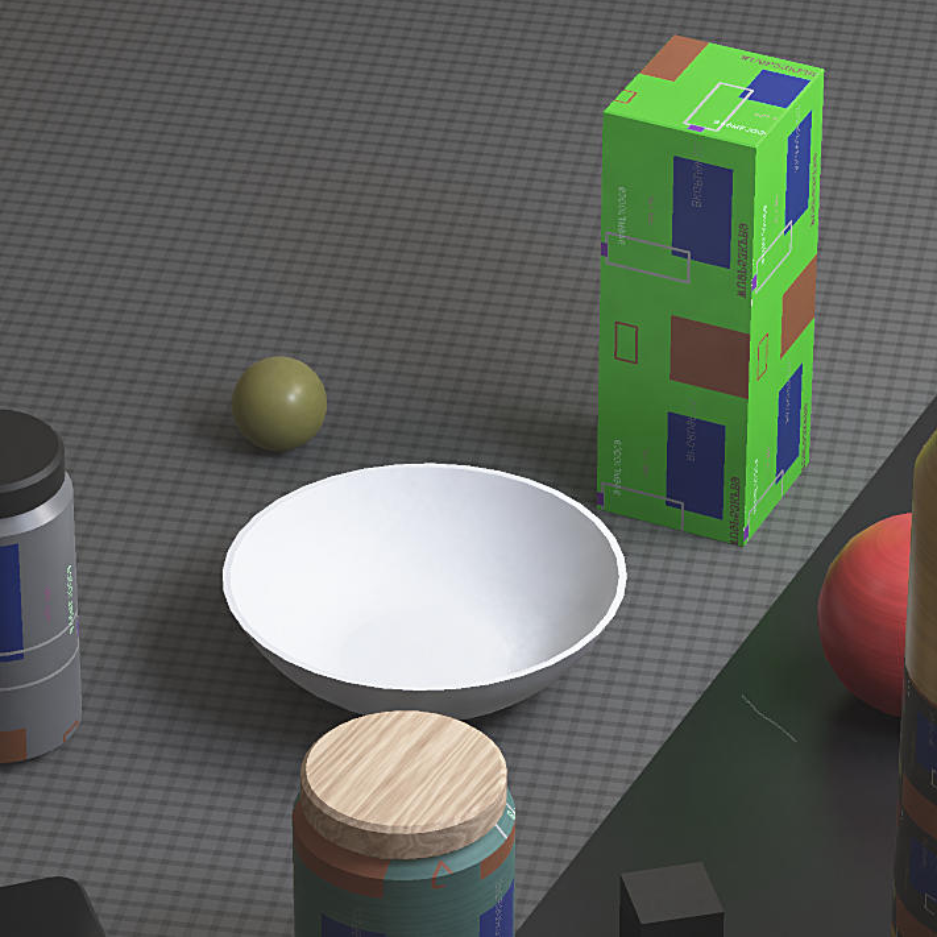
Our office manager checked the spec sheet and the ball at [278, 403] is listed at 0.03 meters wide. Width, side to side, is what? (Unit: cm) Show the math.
Physical size ≈ 3.0 cm (your figure)
Answer: 3.0 cm
